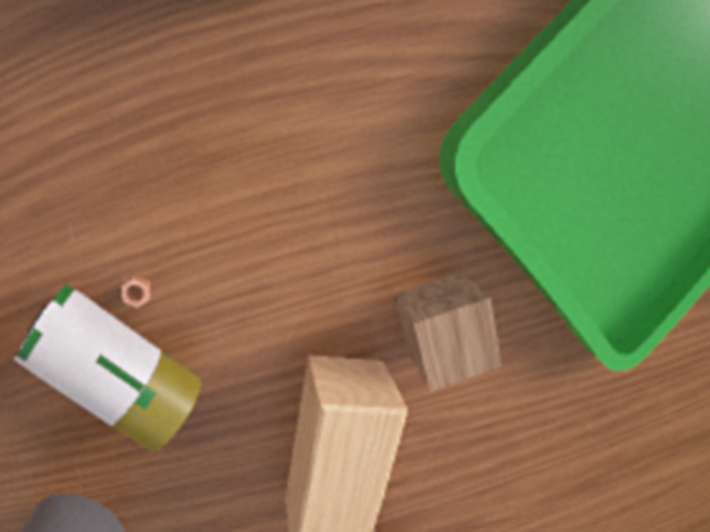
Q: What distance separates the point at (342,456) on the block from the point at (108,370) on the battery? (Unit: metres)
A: 0.085 m
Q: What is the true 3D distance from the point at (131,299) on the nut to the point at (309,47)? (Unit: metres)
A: 0.109 m
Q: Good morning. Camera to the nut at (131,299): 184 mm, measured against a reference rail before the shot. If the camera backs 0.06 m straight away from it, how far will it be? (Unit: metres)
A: 0.244 m
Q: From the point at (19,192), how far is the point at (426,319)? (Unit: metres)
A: 0.147 m
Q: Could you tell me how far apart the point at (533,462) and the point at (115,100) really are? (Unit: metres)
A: 0.237 m
